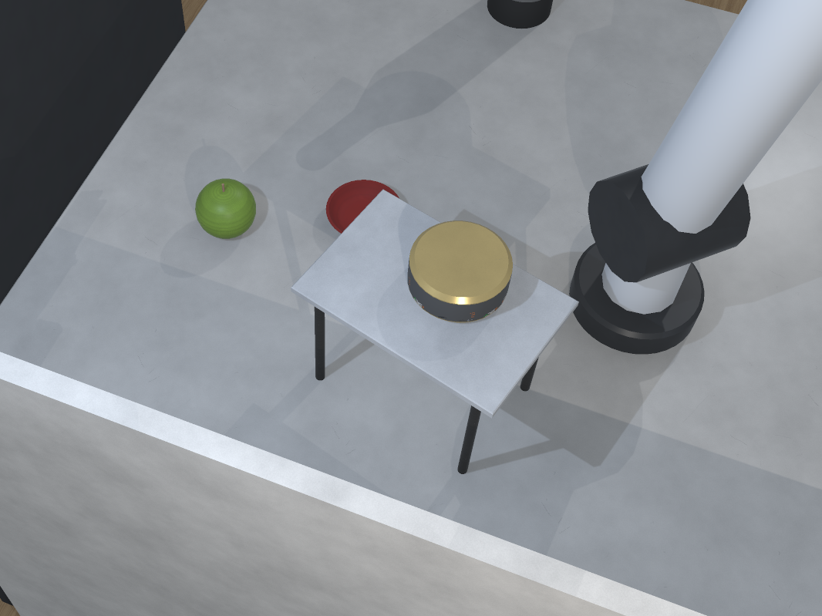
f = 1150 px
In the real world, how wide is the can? approx. 3.2 inches
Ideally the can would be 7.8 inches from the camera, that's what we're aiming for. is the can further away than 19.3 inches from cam yes
